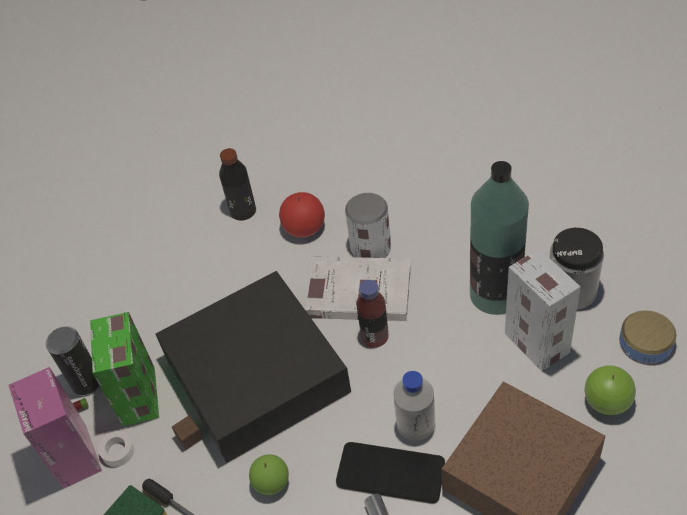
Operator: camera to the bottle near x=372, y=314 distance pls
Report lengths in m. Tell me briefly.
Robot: That's 1.53 metres.
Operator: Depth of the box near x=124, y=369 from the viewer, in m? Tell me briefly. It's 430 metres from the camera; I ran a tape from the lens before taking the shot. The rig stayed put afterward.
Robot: Roughly 1.44 metres. The 430 metres figure must have the wrong number or unit.
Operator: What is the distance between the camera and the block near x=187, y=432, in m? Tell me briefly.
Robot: The block near x=187, y=432 sits about 1.5 metres away.
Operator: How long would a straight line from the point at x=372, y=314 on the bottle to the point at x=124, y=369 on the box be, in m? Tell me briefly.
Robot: About 0.39 metres, straight-line.
